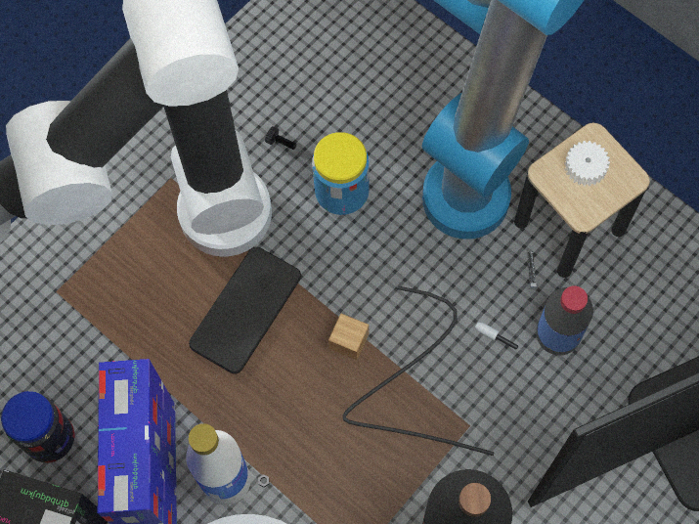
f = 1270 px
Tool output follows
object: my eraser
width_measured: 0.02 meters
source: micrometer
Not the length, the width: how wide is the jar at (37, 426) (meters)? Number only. 0.06
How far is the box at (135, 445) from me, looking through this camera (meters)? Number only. 1.36
